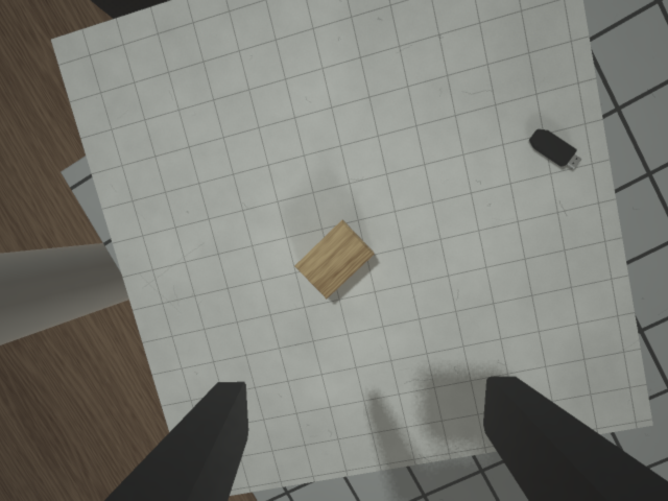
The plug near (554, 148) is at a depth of 8.5 inches.
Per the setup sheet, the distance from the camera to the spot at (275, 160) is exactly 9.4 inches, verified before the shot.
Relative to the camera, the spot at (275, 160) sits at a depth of 9.4 inches.
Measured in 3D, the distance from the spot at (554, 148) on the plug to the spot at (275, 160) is 7.8 inches.
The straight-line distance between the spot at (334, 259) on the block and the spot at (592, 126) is 7.9 inches.
